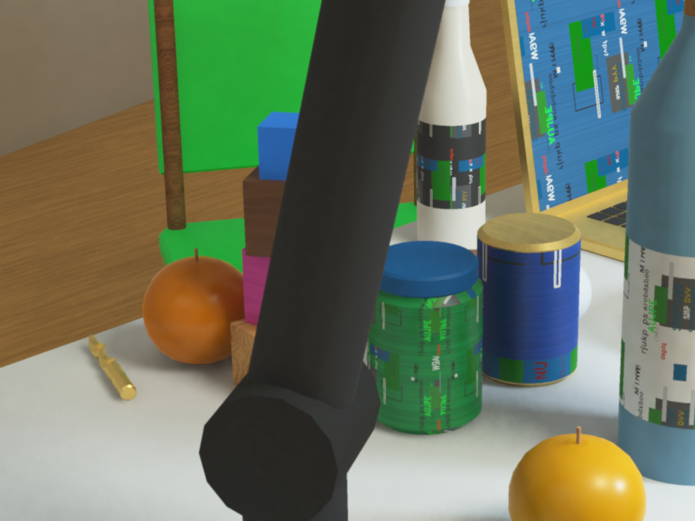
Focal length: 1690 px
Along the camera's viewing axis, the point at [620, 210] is 1532 mm out.
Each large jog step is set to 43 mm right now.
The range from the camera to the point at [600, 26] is 1549 mm.
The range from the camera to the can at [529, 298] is 1188 mm.
